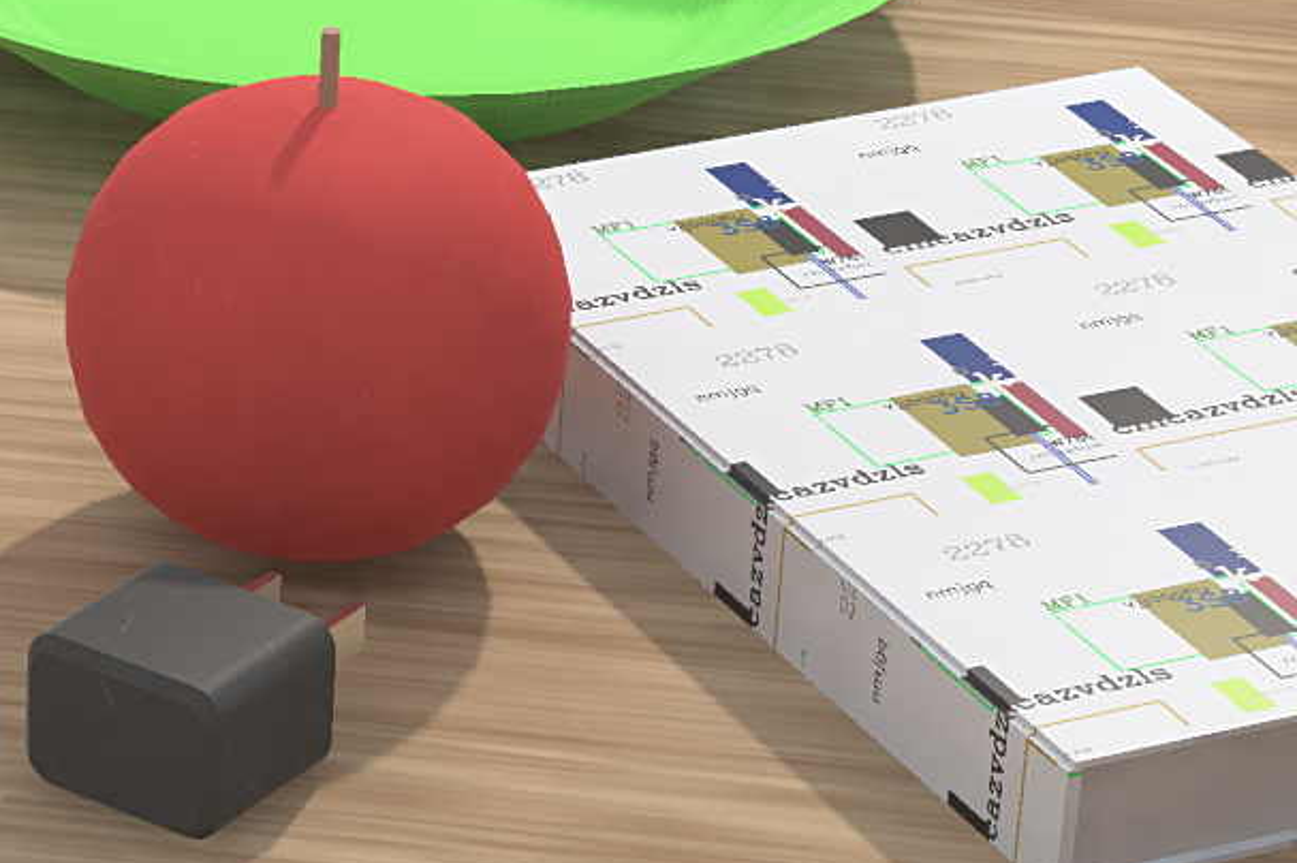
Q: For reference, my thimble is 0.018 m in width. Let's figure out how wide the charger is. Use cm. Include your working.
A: Depth ≈ 82.6 cm
Edges: (34, 638), (330, 737)
Size in pixels = √((330 − 34)² + (737 − 638)²) = 312 px
Focal length ≈ 6870 px
True size = depth × size in pixels ÷ focal length = 82.6 × 312 ÷ 6870 = 3.8 cm
